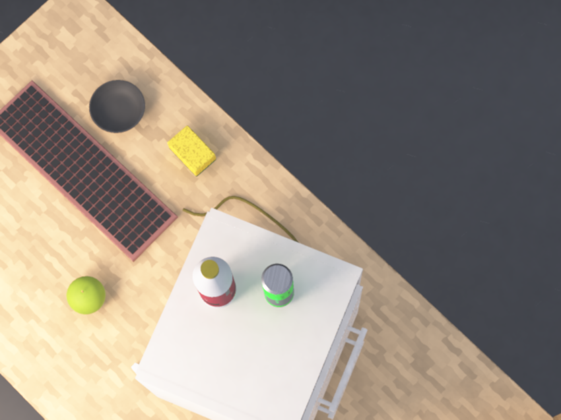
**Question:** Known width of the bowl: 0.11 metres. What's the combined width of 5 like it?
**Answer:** That would be 0.55 metres.

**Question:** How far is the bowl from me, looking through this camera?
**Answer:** It's 2.51 metres away.

